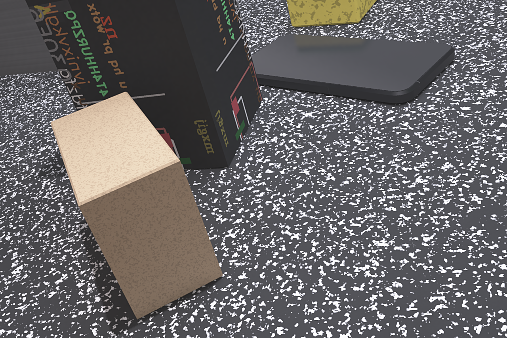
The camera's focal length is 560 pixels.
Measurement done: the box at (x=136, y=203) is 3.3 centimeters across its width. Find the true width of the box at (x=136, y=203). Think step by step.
Physical size = 3.3 cm (given)
No estimate is needed, so the answer is 3.3 cm.
